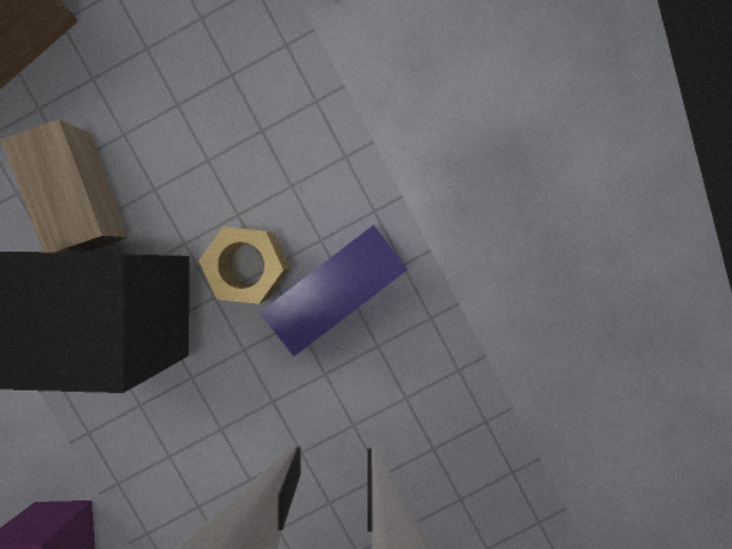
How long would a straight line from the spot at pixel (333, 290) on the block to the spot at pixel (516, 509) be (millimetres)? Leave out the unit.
172
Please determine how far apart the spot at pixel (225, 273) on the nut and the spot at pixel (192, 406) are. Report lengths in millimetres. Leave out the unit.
84
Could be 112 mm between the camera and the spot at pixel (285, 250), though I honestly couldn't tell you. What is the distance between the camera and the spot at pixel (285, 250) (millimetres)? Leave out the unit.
214
